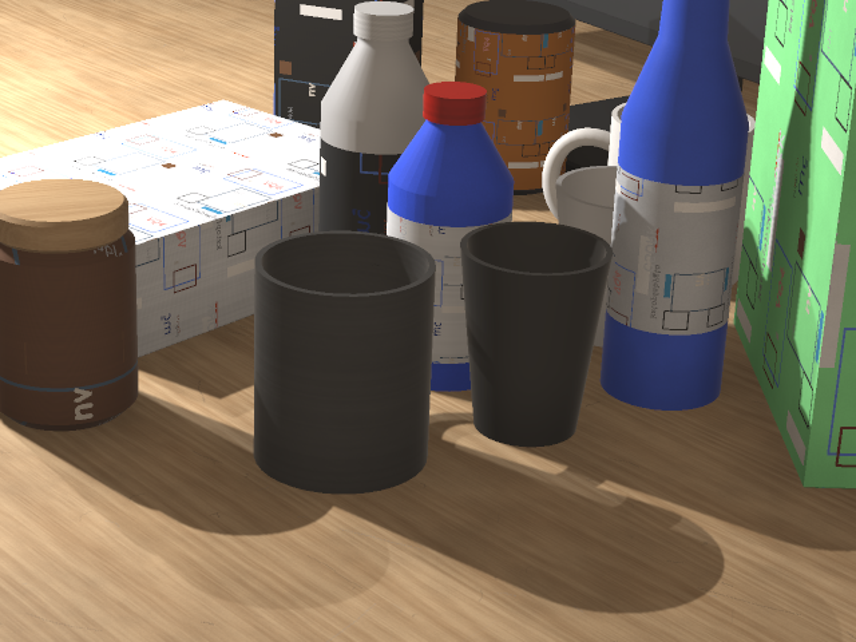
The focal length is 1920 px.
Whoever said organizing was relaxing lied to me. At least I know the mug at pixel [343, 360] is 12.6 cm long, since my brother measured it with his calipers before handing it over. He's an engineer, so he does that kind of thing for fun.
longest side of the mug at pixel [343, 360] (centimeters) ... 12.6
